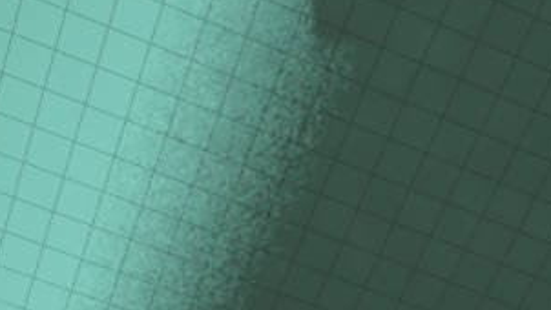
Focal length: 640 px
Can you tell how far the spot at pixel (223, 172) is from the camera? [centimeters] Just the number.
16.3
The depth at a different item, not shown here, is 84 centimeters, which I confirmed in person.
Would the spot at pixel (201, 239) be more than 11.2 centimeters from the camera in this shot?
yes
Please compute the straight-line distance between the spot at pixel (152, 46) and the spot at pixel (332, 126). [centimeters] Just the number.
4.6
